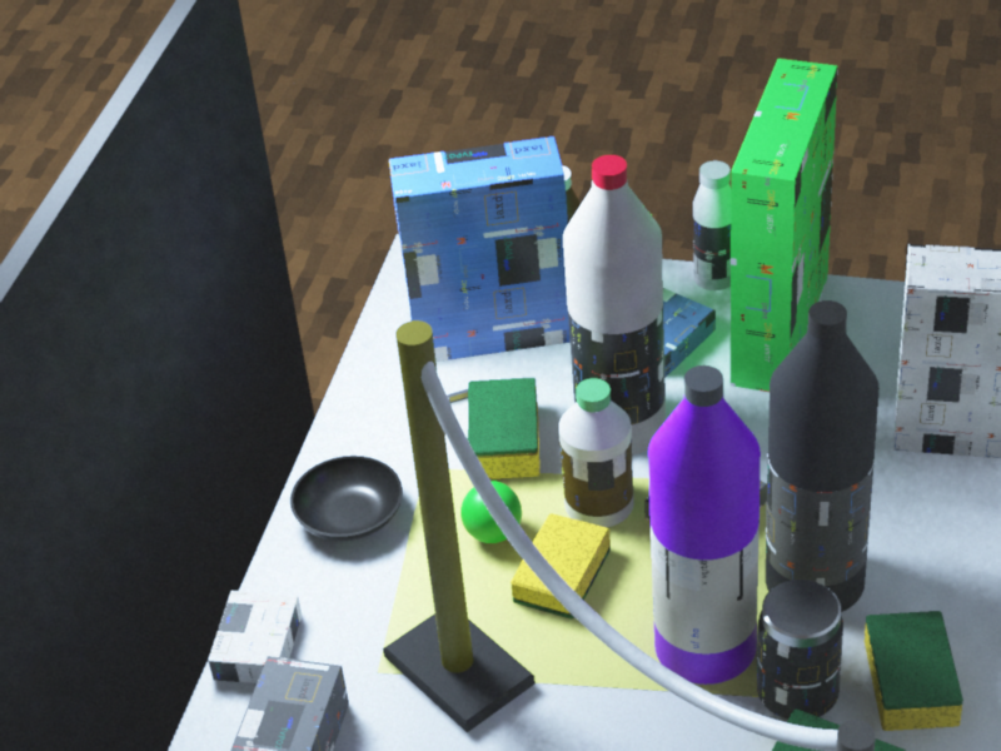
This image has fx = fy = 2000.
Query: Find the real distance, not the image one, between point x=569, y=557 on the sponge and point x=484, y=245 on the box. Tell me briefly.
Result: Straight-line distance, point x=569, y=557 on the sponge to point x=484, y=245 on the box: 34 cm.
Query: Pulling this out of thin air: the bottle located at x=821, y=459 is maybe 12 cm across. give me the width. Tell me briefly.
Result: The width of the bottle located at x=821, y=459 is 9 cm.
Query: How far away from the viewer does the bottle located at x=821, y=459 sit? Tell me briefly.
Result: Measured from the camera, the bottle located at x=821, y=459 is 162 cm away.
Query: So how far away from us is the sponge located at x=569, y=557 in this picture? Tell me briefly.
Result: The sponge located at x=569, y=557 is at a depth of 178 cm.
